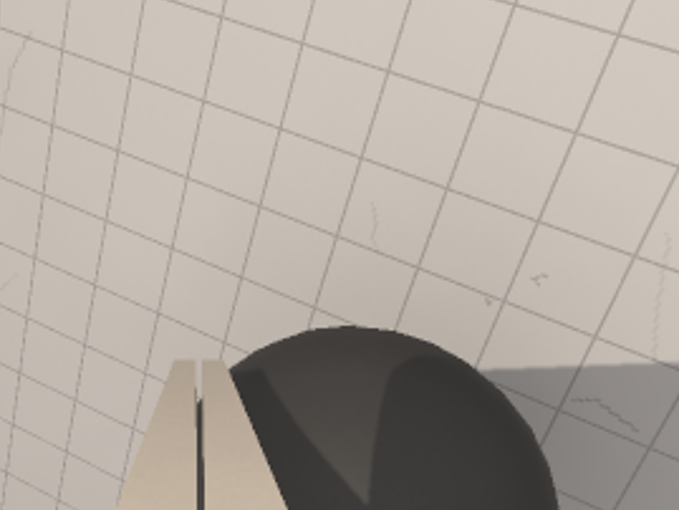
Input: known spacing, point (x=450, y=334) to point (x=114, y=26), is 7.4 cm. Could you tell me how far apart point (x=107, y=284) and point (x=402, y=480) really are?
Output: 8 cm
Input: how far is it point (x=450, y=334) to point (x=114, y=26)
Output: 7.4 cm
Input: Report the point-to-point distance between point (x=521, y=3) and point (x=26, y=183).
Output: 9.2 cm
